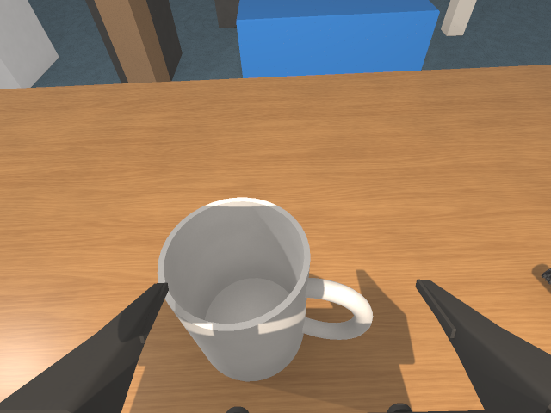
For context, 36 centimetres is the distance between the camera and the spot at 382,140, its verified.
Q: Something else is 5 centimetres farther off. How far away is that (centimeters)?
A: 41 centimetres.
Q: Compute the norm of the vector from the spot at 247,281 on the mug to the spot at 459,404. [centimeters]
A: 15.8 centimetres.
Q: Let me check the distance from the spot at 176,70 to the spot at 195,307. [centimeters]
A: 216.7 centimetres.
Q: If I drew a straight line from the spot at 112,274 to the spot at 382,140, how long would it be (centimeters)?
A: 30.5 centimetres.
